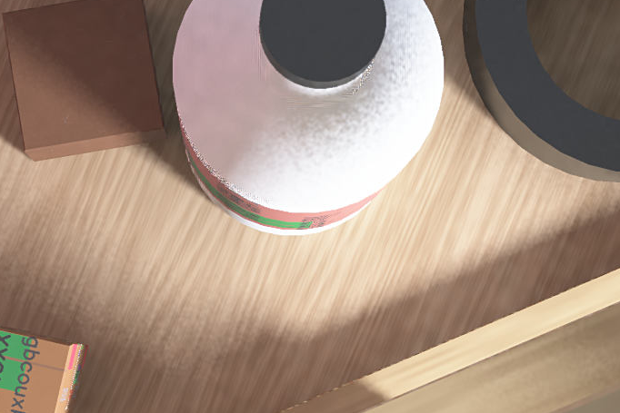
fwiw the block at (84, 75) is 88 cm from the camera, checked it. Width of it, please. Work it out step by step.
Distance = 88.0 cm (from the question)
Opposite edges: (13, 88), (153, 64)
Size in the image = √((153 − 13)² + (88 − 64)²) = 142 px
Focal length ≈ 2650 px
True size = distance × size in the image ÷ focal length = 88.0 × 142 ÷ 2650 = 4.7 cm
